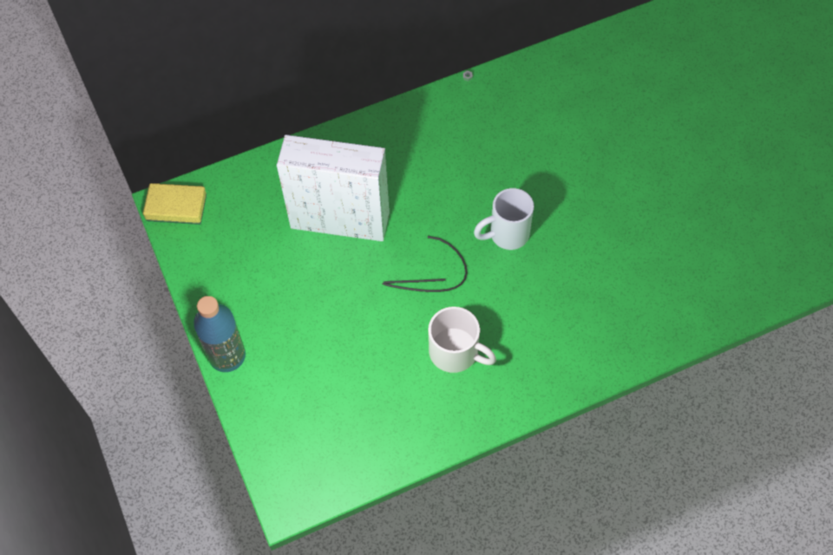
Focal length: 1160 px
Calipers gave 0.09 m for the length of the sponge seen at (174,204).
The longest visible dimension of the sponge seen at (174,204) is 0.09 m.
